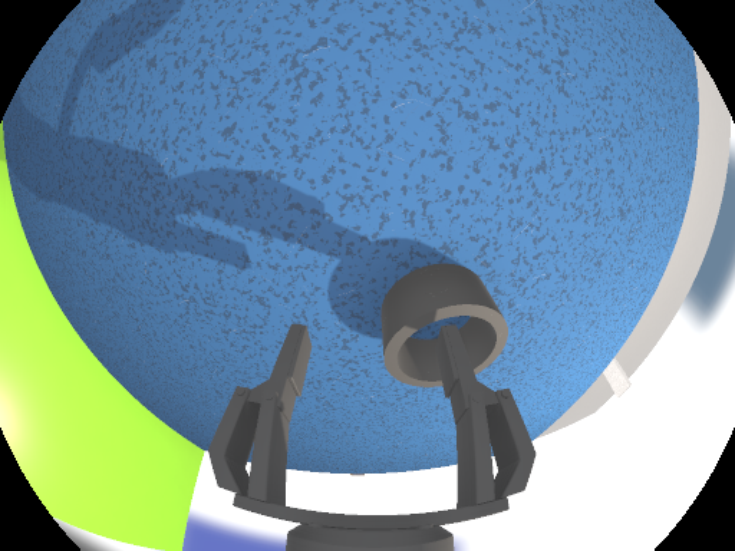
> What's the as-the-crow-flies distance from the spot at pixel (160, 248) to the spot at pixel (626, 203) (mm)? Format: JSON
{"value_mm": 451}
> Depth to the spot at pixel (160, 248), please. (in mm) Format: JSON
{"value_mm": 170}
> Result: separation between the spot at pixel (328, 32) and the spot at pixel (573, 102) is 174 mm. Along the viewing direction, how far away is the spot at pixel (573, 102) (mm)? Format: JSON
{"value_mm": 103}
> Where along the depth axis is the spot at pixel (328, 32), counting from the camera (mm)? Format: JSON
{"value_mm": 92}
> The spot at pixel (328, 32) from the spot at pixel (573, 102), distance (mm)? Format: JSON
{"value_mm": 174}
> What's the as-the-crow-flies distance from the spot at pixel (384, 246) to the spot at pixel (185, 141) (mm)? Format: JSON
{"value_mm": 165}
